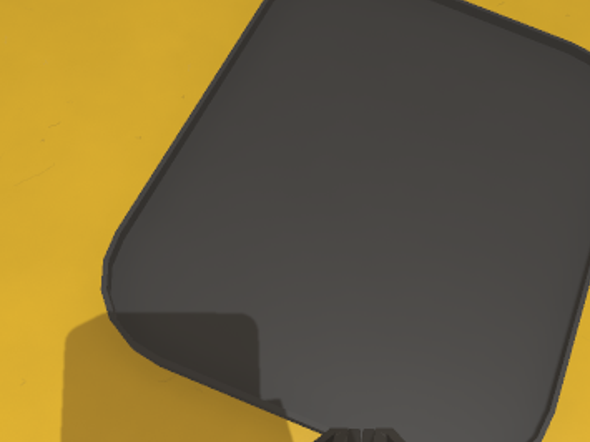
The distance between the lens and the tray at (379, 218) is 41 centimeters.
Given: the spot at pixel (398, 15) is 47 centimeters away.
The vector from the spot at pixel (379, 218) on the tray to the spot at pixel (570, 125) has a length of 14 centimeters.
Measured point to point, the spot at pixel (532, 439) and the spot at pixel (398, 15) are 28 centimeters apart.
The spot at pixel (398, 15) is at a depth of 47 centimeters.
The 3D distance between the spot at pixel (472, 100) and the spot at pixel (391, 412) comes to 20 centimeters.
